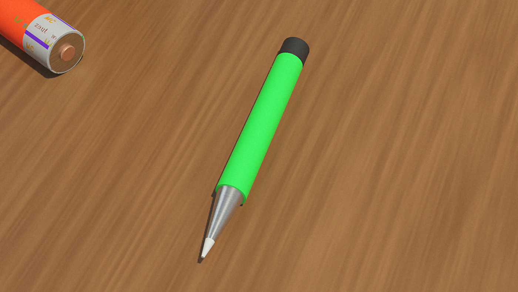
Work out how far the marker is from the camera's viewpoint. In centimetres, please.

~30.9 centimetres.

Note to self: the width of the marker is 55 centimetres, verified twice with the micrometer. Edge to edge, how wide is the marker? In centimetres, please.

That 55 centimetres doesn't fit this picture. I'd estimate 1.2 centimetres.

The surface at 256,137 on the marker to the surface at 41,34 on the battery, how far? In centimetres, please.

~10.4 centimetres.

